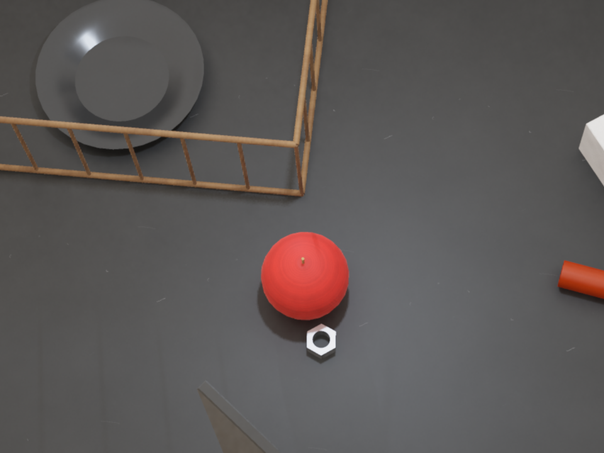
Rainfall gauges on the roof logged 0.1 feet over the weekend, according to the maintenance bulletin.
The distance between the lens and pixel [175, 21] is 5 feet.
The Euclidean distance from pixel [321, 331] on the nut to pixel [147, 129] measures 0.8 feet.
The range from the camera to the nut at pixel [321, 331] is 4.7 feet.
